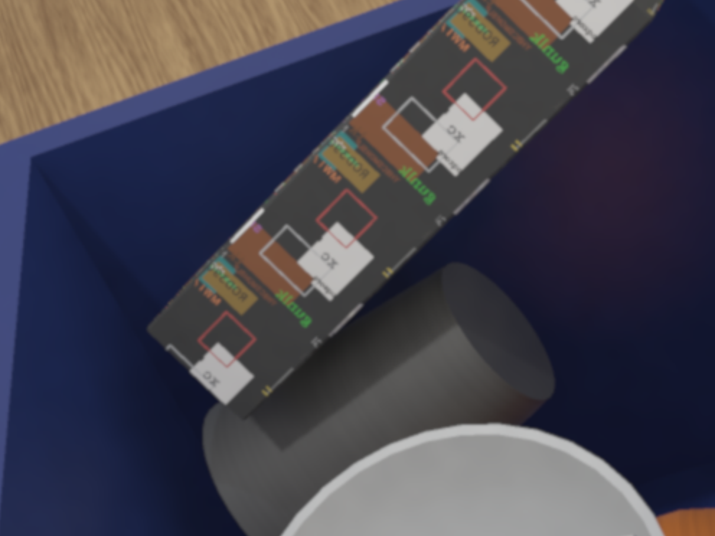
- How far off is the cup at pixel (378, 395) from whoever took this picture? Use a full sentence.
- Seen from the camera, the cup at pixel (378, 395) lies at a depth of 74 cm.
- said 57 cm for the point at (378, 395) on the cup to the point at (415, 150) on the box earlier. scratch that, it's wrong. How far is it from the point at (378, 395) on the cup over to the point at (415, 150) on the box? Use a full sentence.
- The direct distance between the point at (378, 395) on the cup and the point at (415, 150) on the box works out to 9 cm.
